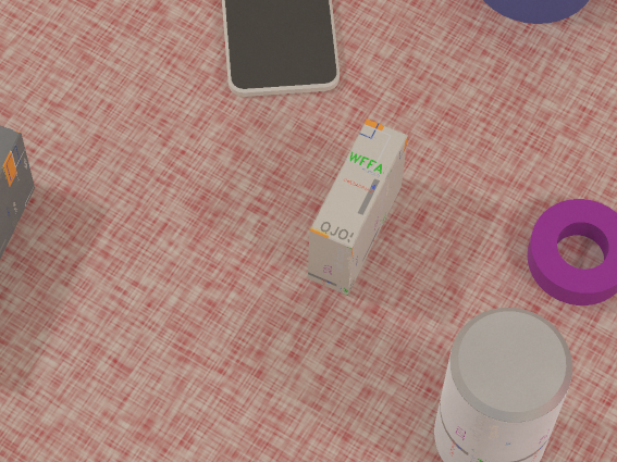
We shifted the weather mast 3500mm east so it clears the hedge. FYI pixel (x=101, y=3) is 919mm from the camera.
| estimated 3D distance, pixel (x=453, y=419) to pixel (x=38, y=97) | 270mm. |
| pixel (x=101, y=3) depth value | 919mm. |
